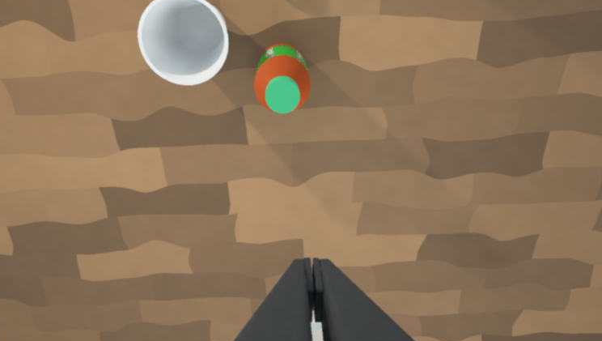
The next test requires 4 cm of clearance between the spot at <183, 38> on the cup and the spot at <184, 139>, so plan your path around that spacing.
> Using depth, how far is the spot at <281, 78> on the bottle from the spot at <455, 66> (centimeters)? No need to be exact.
roughly 23 cm
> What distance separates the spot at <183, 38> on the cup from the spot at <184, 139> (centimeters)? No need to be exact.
roughly 12 cm
